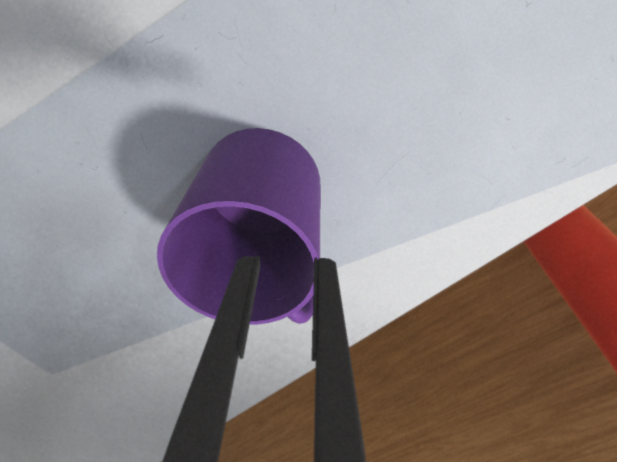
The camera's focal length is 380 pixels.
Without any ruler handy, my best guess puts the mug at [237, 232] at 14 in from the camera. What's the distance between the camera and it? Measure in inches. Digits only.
11.7

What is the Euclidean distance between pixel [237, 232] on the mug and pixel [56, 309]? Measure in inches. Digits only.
8.6

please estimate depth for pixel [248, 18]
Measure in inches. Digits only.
8.7

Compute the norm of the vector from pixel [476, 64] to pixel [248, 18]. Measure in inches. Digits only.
5.5

